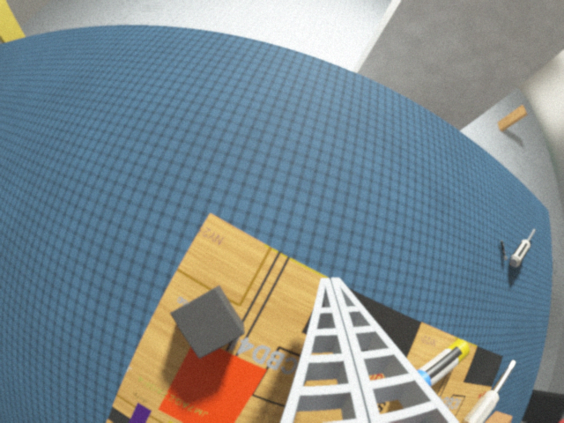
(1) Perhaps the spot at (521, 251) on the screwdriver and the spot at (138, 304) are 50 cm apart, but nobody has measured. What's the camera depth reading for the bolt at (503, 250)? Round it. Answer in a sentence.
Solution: The camera is 18 cm from the bolt at (503, 250).
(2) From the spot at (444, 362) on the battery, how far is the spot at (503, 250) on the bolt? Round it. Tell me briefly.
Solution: Around 15 cm, point to point.
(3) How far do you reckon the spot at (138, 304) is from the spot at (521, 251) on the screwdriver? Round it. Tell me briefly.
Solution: Estimated: 36 cm.
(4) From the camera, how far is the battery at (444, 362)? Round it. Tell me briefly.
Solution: Depth: 12 cm.
